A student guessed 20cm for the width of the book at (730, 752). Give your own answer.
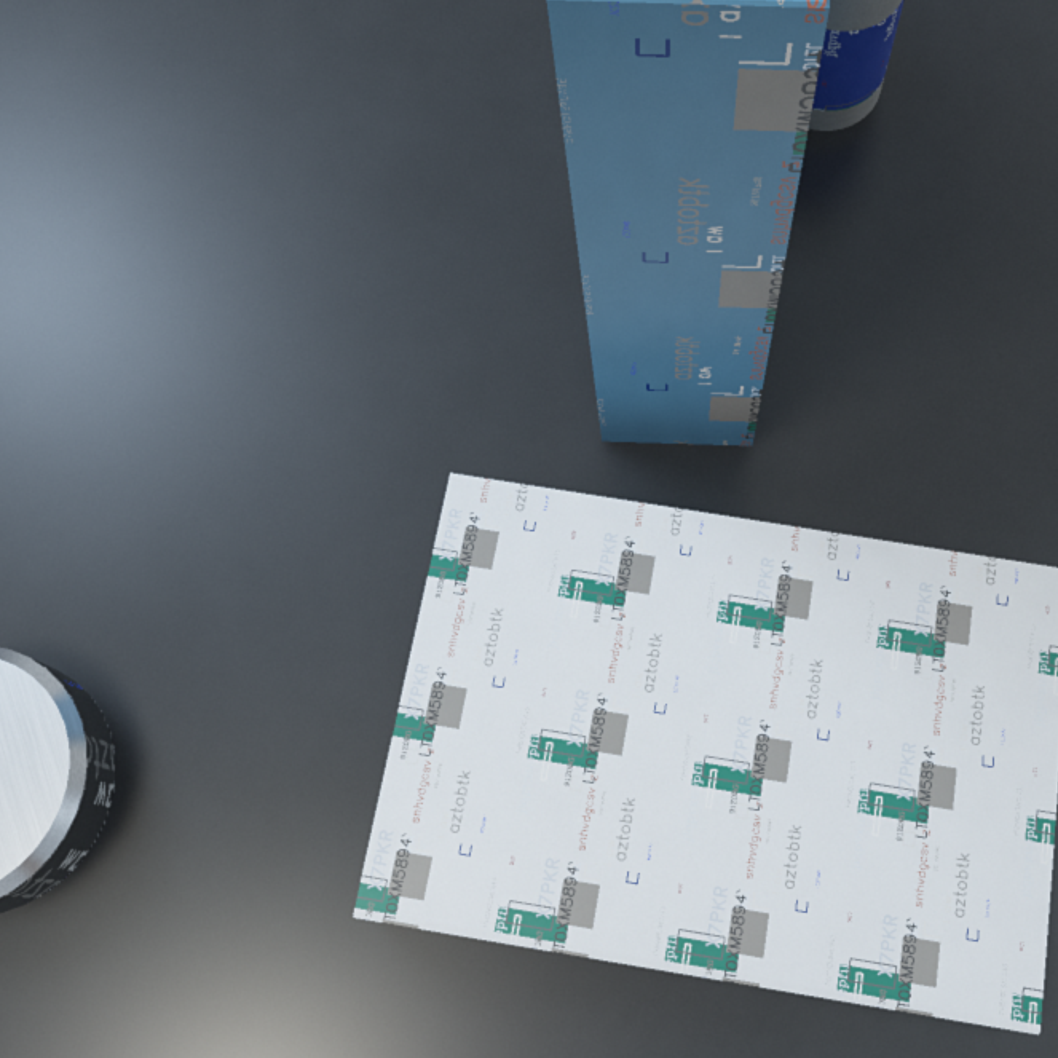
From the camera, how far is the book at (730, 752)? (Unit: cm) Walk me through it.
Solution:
True size ≈ 14.5 cm
Edges: (696, 976), (773, 524)
Size in the image = sqrt((773 - 696)^2 + (976 - 524)^2) = 459 px
Focal length ≈ 1490 px
Distance = focal length * true size / size in the image = 1490 * 14.5 / 459 = 47.1 cm
